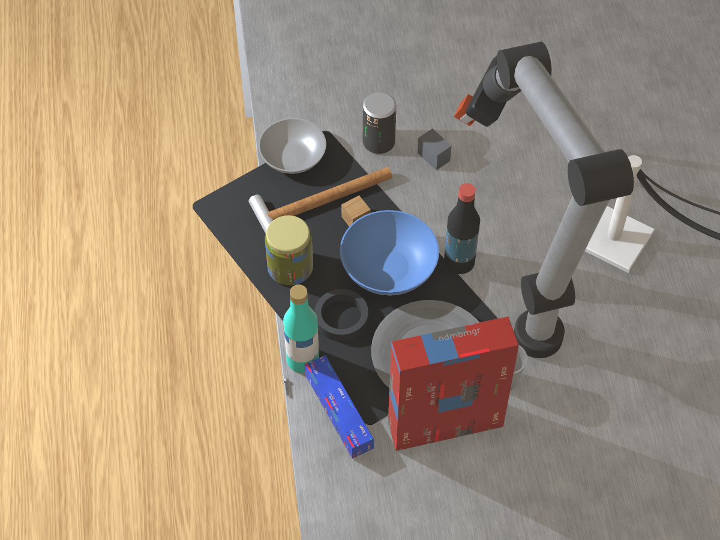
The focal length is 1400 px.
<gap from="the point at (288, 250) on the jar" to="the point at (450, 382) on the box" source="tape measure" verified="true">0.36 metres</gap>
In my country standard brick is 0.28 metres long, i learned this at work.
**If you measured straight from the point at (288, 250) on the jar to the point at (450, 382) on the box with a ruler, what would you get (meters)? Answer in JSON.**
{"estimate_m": 0.36}

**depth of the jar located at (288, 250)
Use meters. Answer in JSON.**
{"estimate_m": 2.1}

